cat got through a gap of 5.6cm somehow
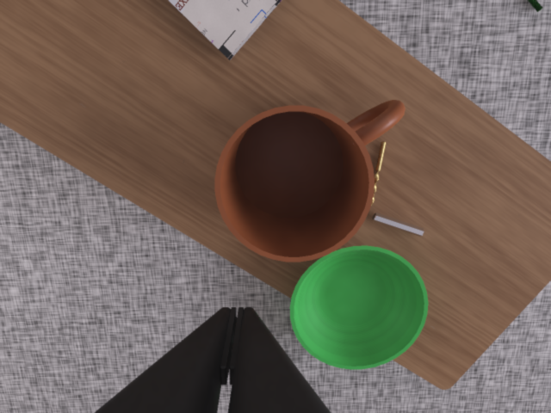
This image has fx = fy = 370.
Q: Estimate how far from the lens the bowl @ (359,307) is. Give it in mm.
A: 311
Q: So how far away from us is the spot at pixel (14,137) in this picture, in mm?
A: 280
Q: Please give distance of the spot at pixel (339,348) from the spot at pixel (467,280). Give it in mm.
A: 120
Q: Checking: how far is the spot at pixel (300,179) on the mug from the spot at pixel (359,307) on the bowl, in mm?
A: 120
